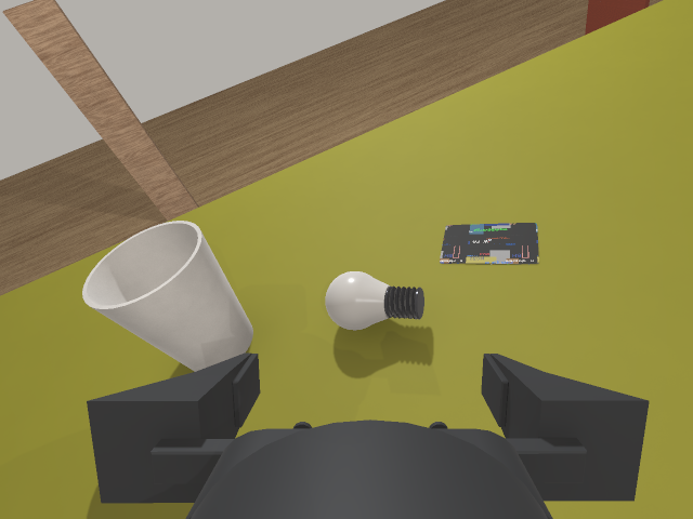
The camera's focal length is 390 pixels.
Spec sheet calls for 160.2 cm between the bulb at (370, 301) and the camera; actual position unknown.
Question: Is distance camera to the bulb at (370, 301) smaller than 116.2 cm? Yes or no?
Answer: Yes

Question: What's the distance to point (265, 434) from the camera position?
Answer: Around 9.3 cm.

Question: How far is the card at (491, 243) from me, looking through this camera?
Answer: The camera is 35.3 cm from the card at (491, 243).

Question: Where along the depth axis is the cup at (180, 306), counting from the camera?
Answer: 28.2 cm.

